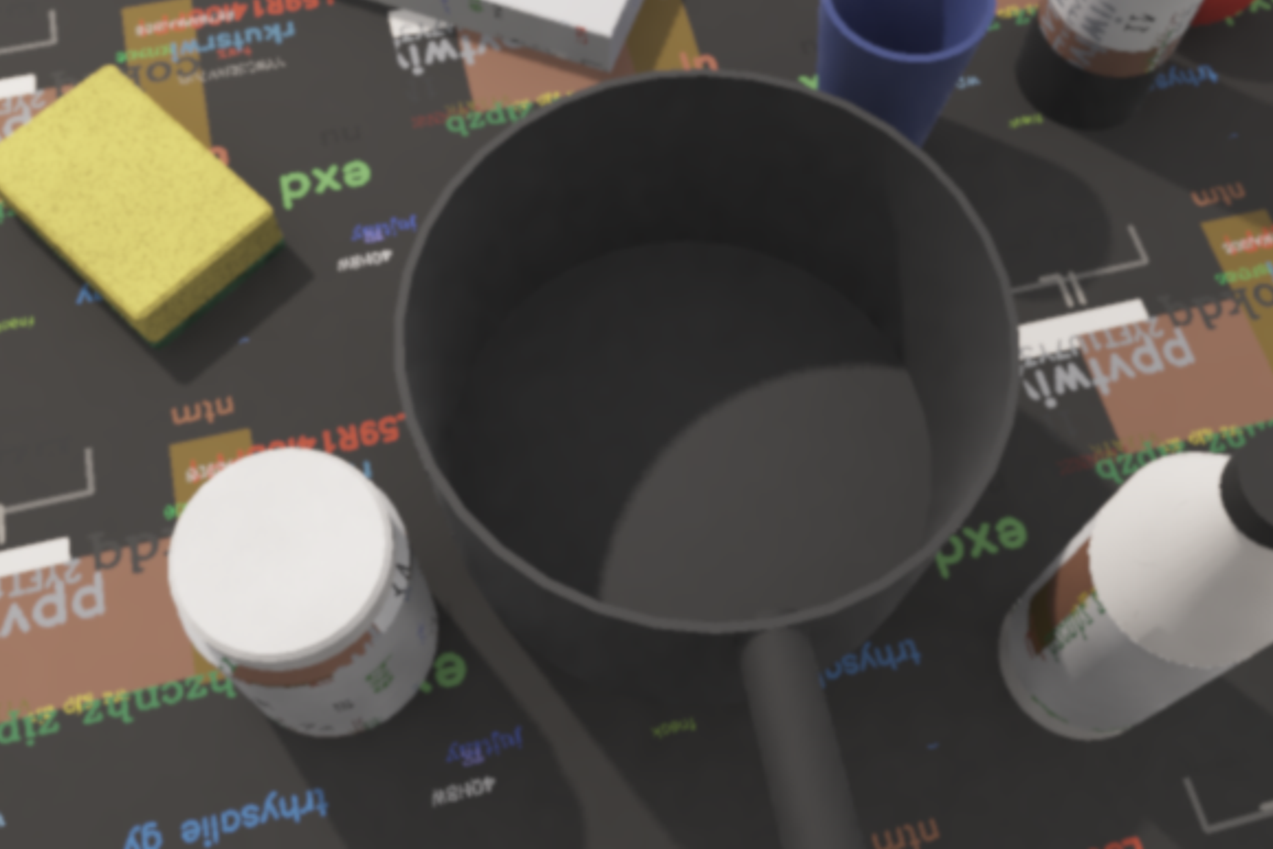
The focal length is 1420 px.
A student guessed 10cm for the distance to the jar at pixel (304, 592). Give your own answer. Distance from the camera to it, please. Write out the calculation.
Physical size ≈ 6.9 cm
Edges: (225, 673), (392, 507)
Size in the image = √((392 − 225)² + (673 − 507)²) = 235 px
Distance = focal length × physical size ÷ size in the image = 1420 × 6.9 ÷ 235 = 41.7 cm
